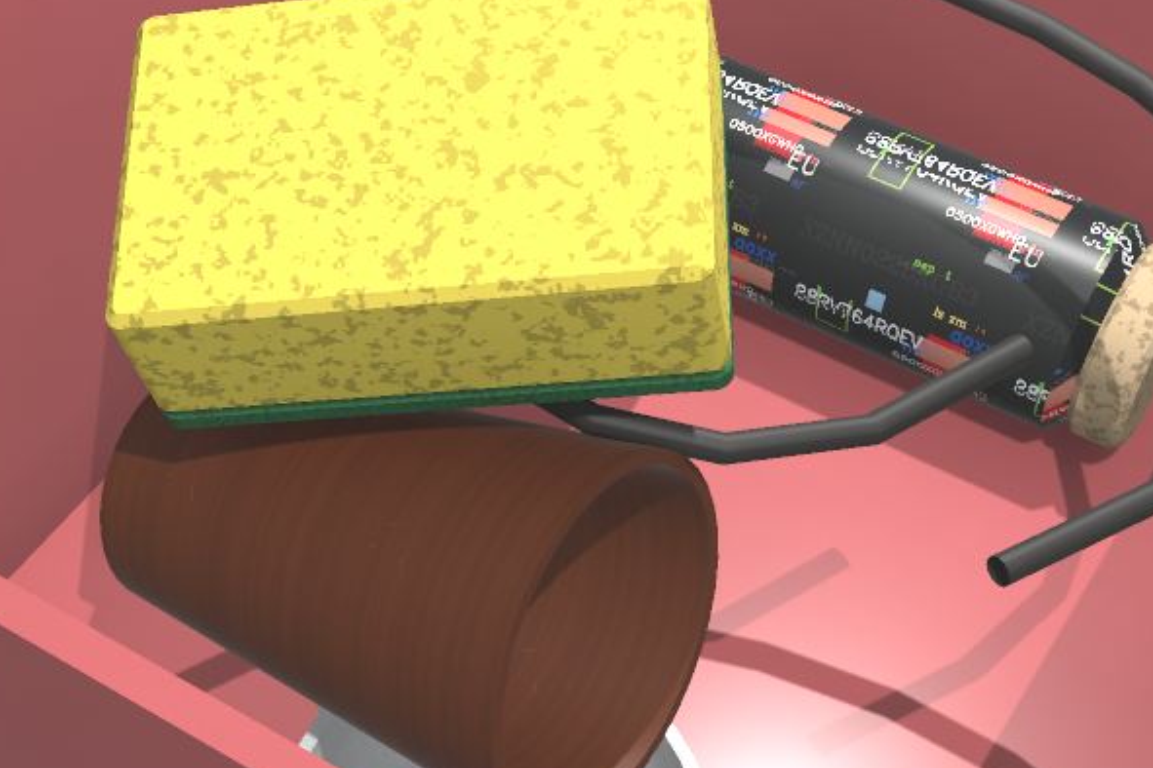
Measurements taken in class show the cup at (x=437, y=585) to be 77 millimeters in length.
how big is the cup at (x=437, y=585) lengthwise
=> 77 millimeters
